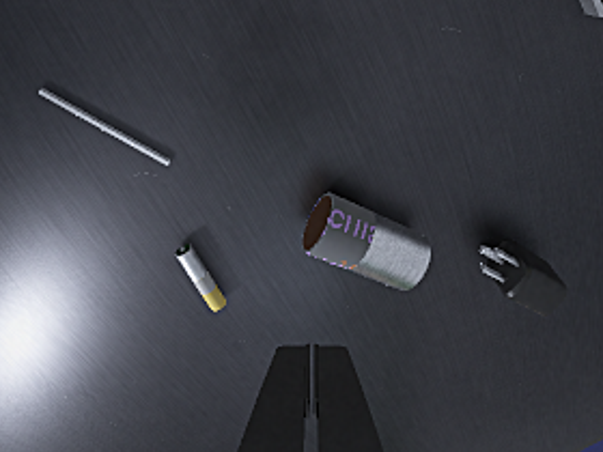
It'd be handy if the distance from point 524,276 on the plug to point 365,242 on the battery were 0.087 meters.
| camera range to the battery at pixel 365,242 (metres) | 0.221 |
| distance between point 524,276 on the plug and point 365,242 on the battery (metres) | 0.098 |
